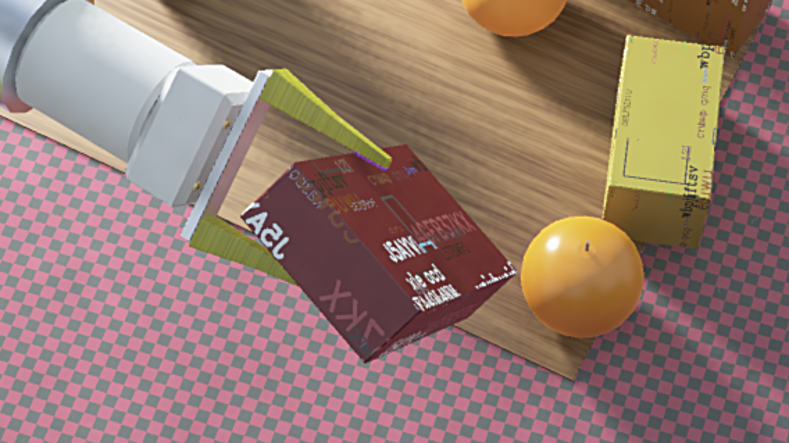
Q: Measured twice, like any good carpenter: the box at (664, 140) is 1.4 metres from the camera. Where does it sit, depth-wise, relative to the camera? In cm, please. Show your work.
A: Depth = 140.0 cm (from the question)
Answer: 140.0 cm
